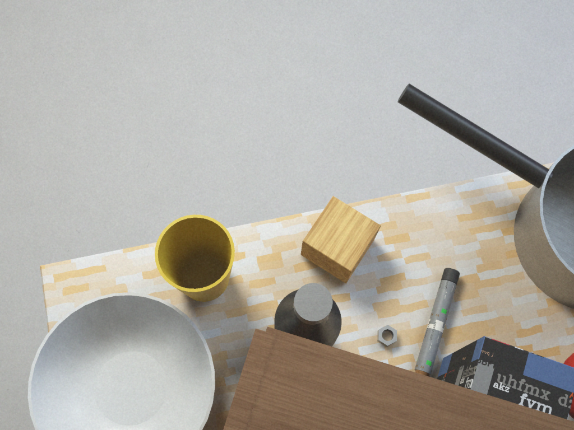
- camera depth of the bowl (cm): 80.1
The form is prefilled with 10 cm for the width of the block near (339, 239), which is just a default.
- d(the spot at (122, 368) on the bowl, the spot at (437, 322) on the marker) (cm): 33.3
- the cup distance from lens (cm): 83.5
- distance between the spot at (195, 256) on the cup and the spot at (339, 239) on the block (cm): 16.1
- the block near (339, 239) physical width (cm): 6
